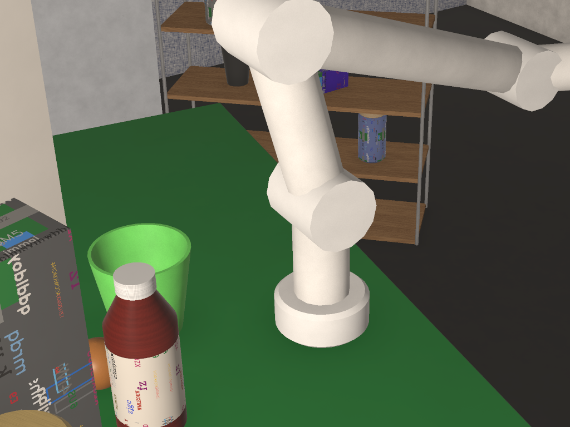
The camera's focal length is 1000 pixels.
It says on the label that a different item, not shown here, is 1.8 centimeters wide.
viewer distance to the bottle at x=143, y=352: 71.6 centimeters
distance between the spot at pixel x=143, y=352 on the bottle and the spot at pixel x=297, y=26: 25.7 centimeters
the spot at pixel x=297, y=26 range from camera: 70 centimeters
